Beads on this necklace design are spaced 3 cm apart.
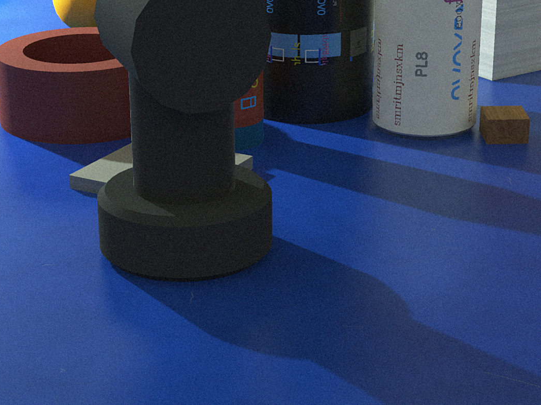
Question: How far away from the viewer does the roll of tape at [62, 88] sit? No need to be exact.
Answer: 85 cm.

